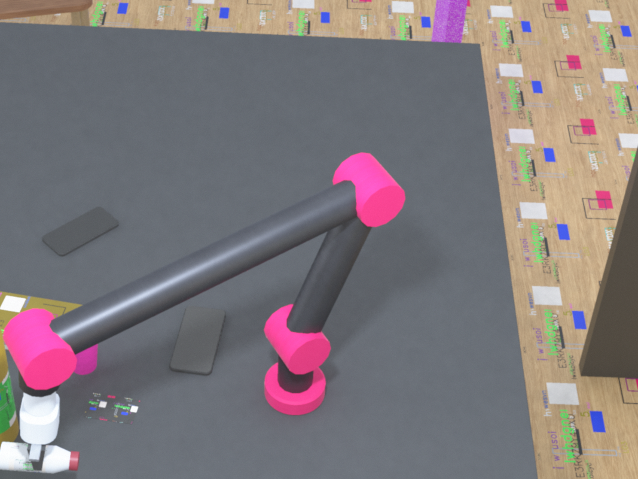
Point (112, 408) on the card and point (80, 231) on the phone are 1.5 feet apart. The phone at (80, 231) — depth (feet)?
8.6 feet.

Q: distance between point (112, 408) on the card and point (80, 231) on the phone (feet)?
1.5 feet.

